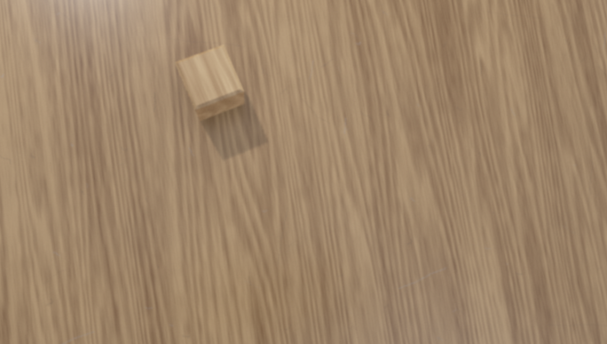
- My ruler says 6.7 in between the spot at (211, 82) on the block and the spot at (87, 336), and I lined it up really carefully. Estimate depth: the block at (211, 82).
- 11.1 in
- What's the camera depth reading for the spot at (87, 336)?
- 11.2 in
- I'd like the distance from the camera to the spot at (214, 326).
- 11.6 in
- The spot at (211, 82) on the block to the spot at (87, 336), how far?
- 6.7 in
